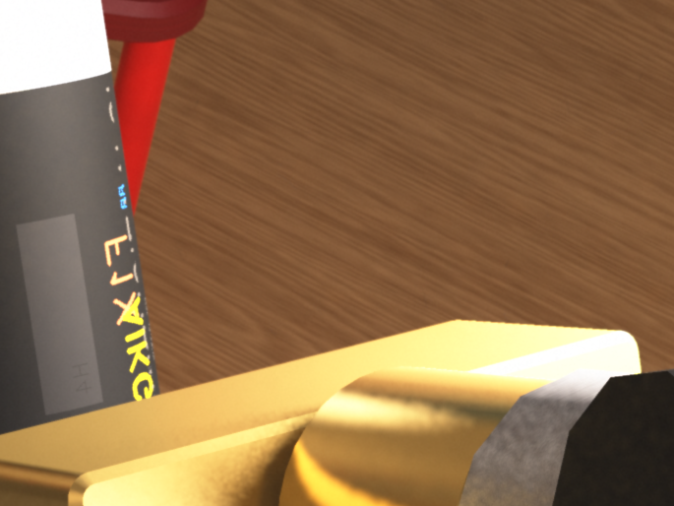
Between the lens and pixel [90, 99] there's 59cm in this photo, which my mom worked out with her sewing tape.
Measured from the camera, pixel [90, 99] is 59cm away.
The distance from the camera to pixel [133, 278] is 60.1cm.
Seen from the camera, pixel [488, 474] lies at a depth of 44.4cm.
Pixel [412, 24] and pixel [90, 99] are 181.7cm apart.
